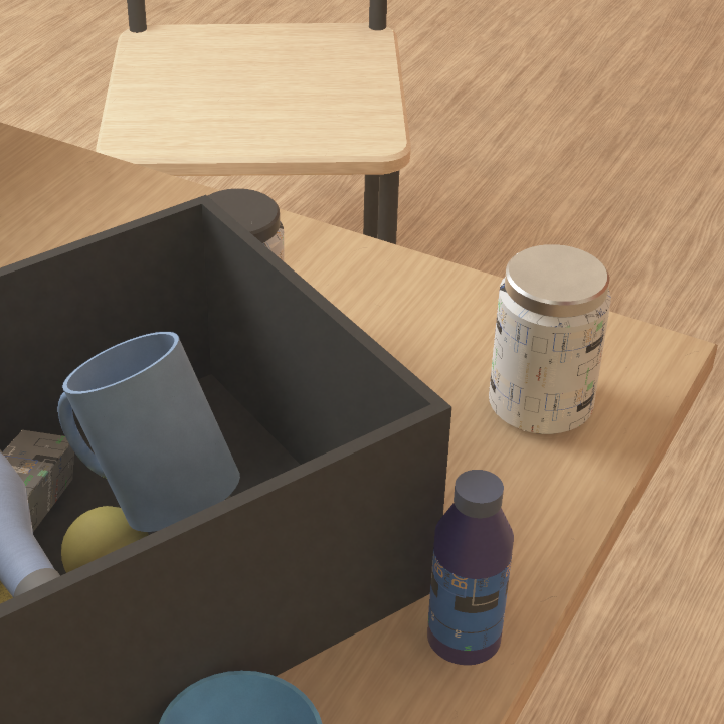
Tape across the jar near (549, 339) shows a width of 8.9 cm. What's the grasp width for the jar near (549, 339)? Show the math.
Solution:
Real span = 8.9 cm (given)
No estimate is needed, so the answer is 8.9 cm.
